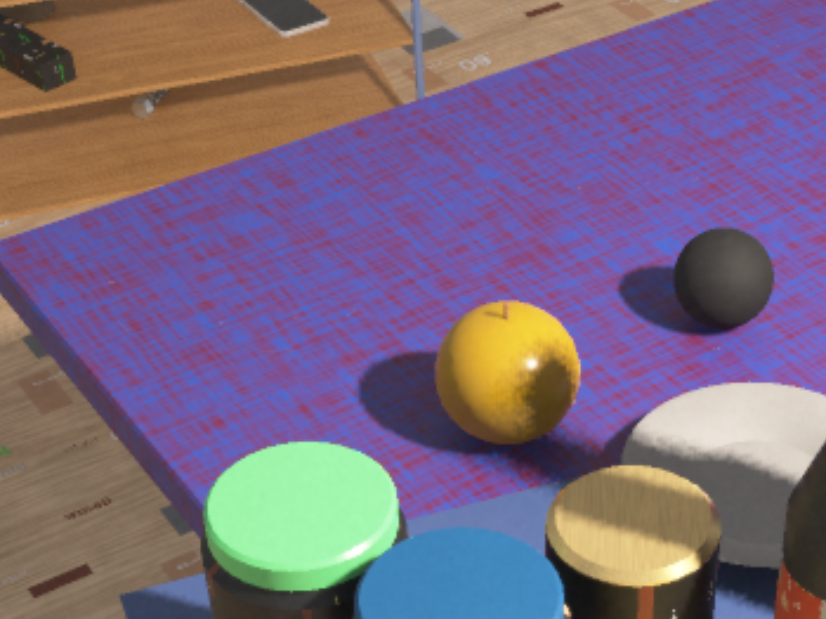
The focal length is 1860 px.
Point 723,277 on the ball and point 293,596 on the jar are 38.2 centimetres apart.
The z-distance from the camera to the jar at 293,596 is 73.8 centimetres.
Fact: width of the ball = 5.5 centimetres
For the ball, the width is 5.5 centimetres.
